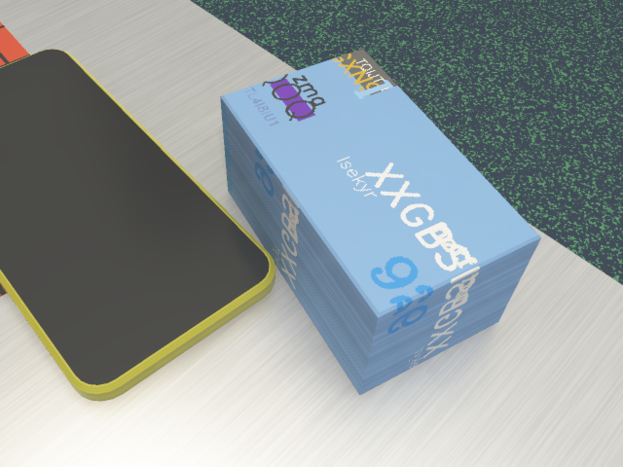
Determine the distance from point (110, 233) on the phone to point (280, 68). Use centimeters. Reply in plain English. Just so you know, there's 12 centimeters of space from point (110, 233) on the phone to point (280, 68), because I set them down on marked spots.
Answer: The answer is 12 centimeters.
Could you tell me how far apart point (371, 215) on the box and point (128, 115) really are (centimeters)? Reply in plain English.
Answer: 12.9 centimeters
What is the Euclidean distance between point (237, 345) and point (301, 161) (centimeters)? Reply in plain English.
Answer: Straight line: 6.6 centimeters.
